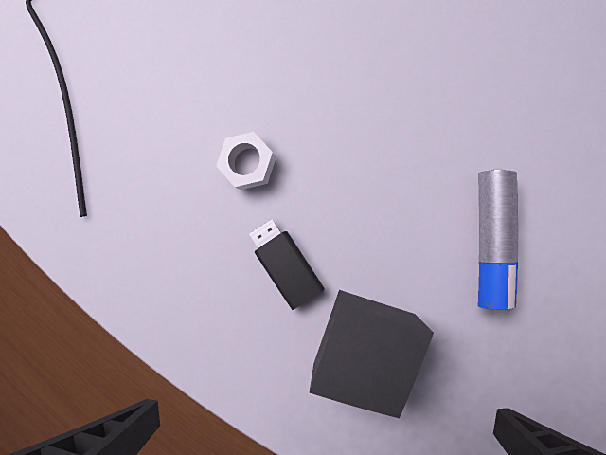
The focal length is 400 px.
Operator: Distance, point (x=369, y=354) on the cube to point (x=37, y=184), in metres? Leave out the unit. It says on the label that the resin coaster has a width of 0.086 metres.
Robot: 0.226
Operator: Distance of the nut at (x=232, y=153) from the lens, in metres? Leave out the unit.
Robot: 0.203
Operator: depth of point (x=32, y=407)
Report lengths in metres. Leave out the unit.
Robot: 1.05
